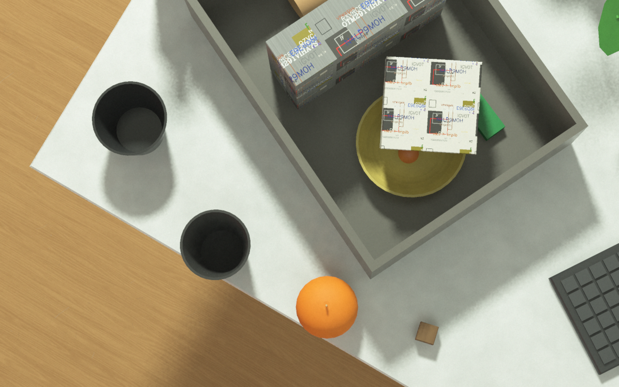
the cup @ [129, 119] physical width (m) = 0.09
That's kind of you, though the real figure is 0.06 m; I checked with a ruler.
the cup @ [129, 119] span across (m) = 0.06
